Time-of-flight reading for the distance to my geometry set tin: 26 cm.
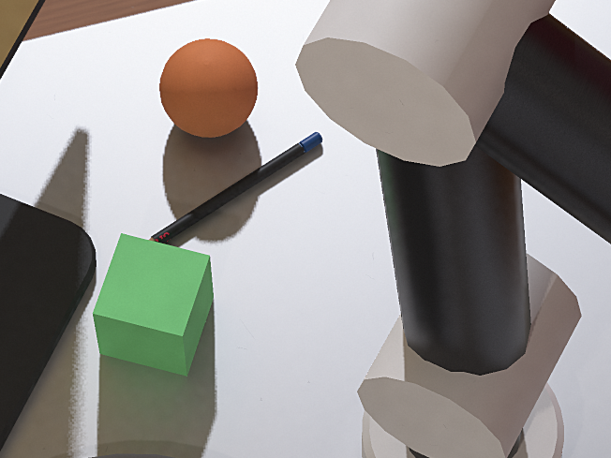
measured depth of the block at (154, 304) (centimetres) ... 155
